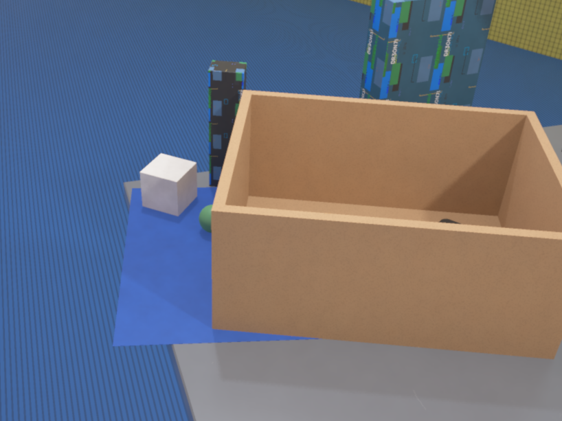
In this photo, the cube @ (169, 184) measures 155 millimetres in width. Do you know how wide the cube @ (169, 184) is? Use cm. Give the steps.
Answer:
True span ≈ 15.5 cm (given)
No estimate is needed, so the answer is 15.5 cm.
